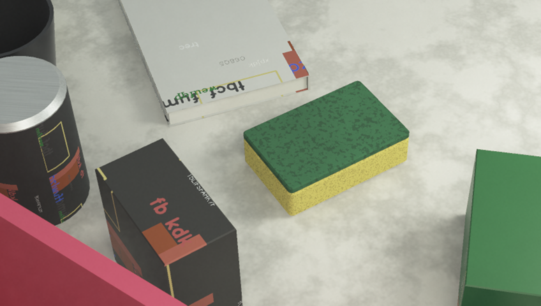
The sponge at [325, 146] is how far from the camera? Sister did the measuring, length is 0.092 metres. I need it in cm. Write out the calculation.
Actual span ≈ 9.2 cm (as stated)
Endpoints: (259, 178), (392, 113)
Apparent span = √((392 - 259)² + (178 - 113)²) = 148 px
Focal length ≈ 1050 px
Distance from the camera = focal length · actual span / apparent span = 1050 · 9.2 / 148 = 65.3 cm
